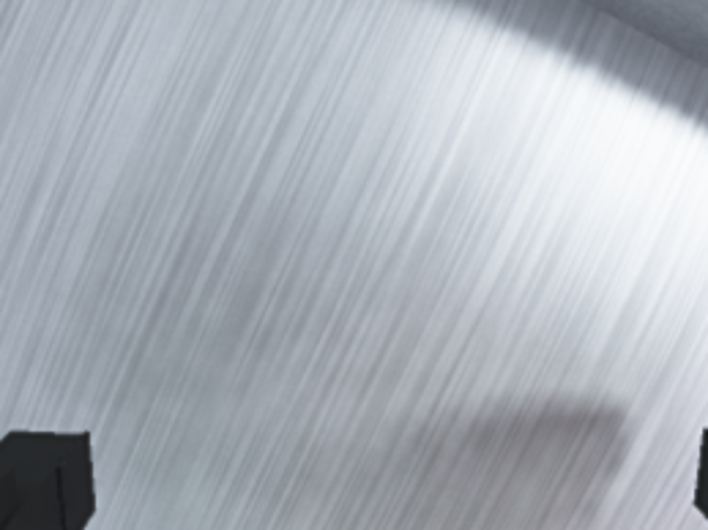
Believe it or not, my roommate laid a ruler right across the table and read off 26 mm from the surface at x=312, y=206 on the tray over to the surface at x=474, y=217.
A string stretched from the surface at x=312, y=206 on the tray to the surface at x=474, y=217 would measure 26 mm.
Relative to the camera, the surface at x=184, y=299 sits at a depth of 143 mm.
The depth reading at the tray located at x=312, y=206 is 142 mm.
